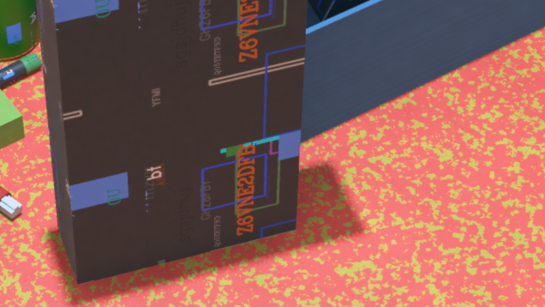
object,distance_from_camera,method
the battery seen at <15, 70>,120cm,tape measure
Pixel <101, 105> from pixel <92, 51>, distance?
approximately 4cm

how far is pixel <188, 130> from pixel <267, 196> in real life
approximately 9cm

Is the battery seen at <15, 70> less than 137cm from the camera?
yes

